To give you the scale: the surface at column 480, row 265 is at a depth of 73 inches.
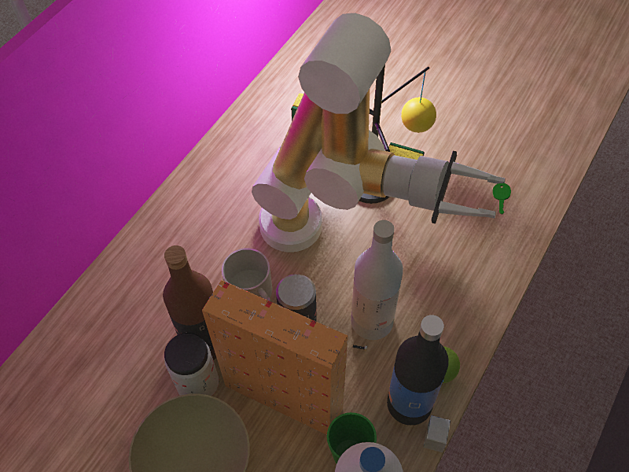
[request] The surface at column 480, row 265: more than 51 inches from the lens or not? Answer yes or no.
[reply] yes
